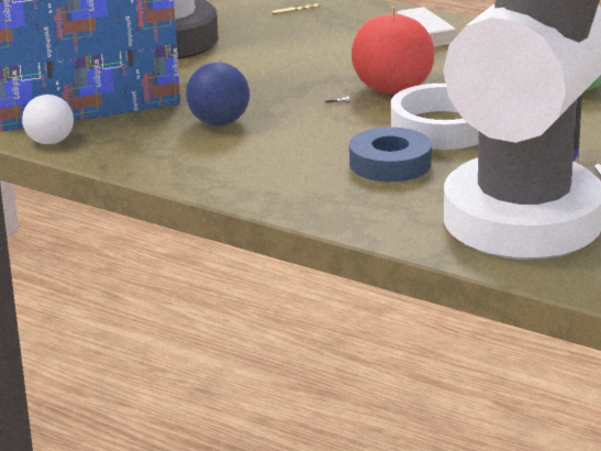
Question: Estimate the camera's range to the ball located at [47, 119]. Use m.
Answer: 1.28 metres

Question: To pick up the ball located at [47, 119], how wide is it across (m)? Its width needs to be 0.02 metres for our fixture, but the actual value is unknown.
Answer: 0.04 metres

